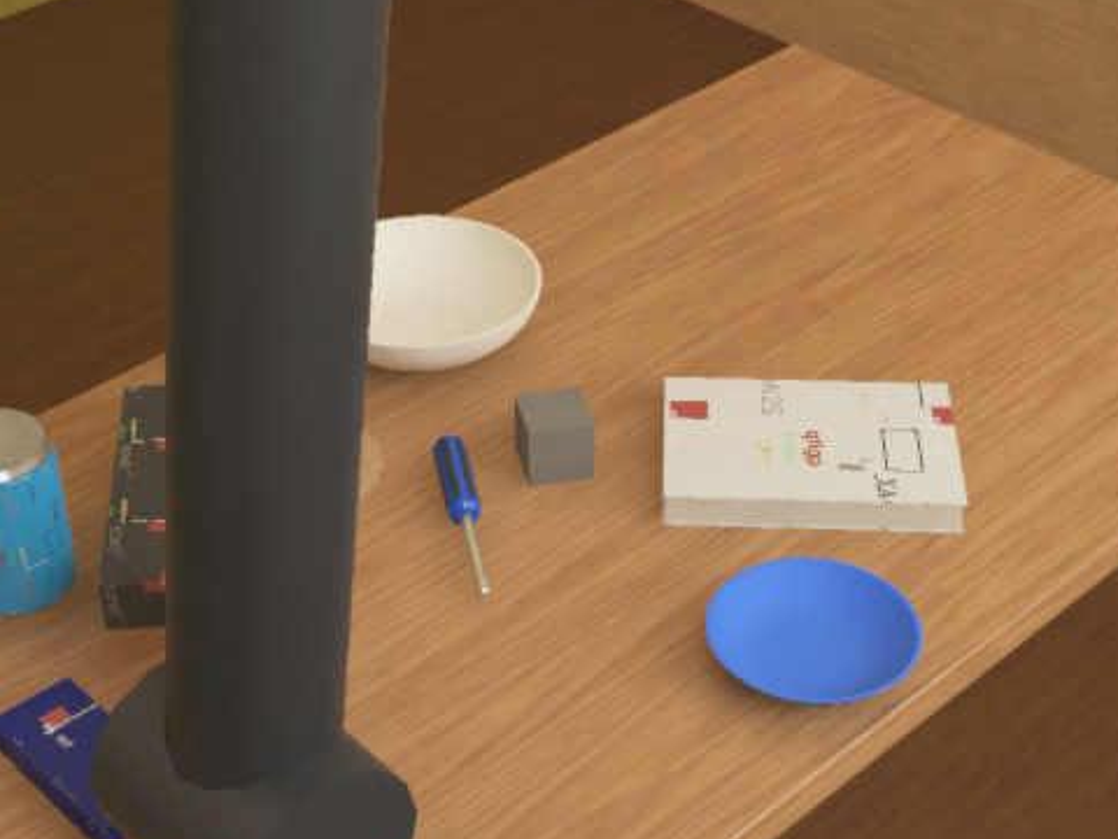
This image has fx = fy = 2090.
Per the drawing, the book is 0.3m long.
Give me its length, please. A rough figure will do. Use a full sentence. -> Along its longest axis, the book measures 0.3m.
